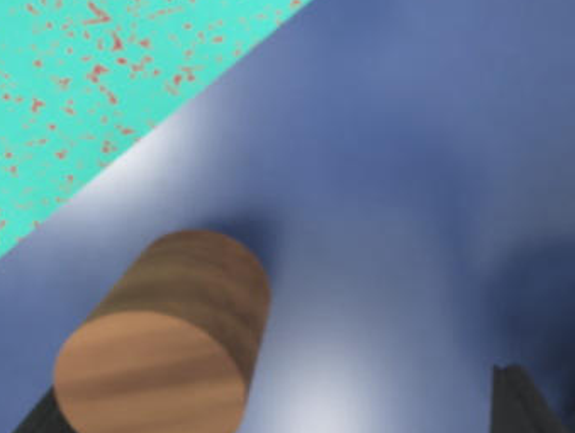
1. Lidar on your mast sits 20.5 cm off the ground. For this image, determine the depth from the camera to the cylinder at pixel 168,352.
8.9 cm
